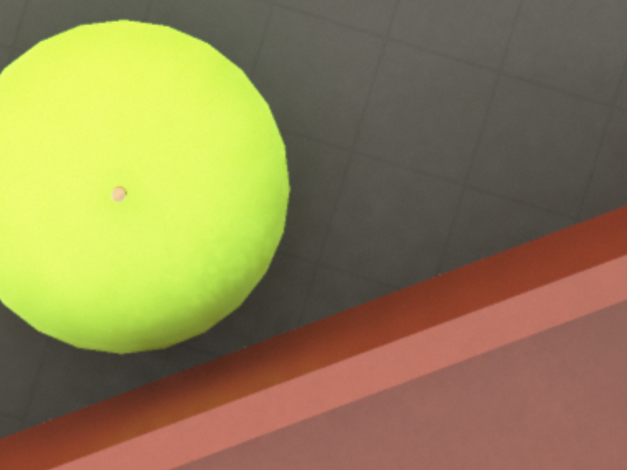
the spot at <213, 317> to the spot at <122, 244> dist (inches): 1.1
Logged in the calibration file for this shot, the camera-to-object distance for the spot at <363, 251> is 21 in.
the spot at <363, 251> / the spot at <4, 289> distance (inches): 3.3
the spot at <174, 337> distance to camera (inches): 19.3
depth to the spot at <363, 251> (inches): 21
